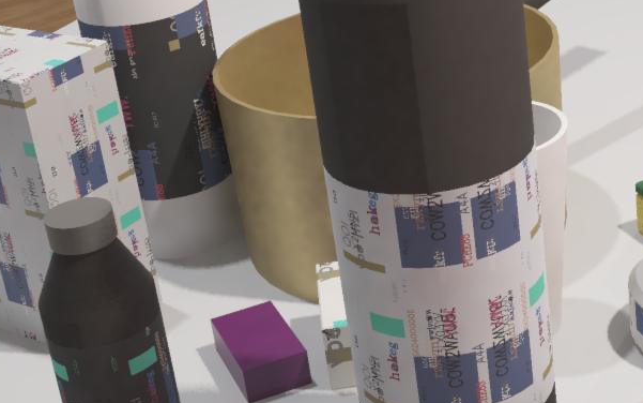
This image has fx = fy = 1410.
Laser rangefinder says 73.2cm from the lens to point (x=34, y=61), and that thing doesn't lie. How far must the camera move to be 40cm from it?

33.2cm

